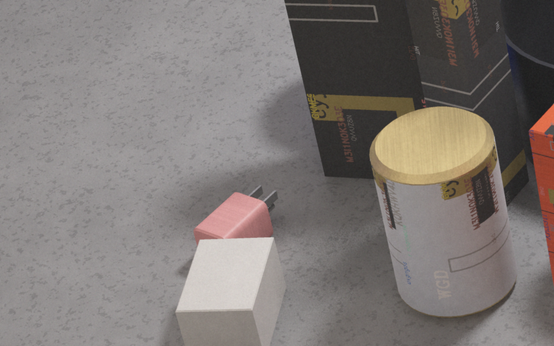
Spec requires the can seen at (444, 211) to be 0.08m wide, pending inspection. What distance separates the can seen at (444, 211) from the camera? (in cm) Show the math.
Real span ~ 7.3 cm
Endpoints: (384, 224), (505, 200)
Span in the image = sqrt((505 - 384)**2 + (224 - 200)**2) = 123 px
Focal length ~ 2300 px
Distance from the camera = focal length * real span / span in the image = 2300 * 7.3 / 123 = 136.5 cm
